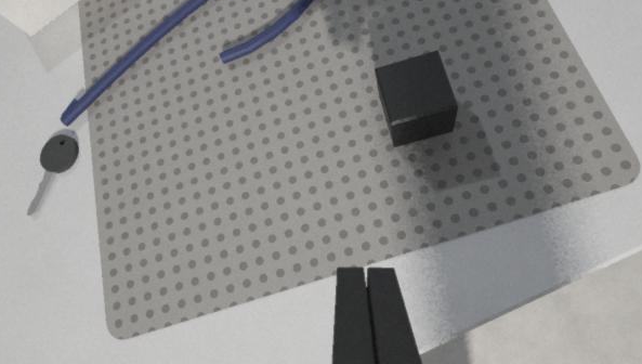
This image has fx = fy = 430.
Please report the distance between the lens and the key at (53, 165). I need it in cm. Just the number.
25.4

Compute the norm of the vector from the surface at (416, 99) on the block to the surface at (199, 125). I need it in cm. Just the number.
12.5

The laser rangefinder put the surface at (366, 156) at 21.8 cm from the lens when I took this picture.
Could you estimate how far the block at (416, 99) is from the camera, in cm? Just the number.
18.9

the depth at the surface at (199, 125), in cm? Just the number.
24.4

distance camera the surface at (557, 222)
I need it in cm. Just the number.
19.1

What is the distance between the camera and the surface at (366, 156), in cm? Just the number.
21.8

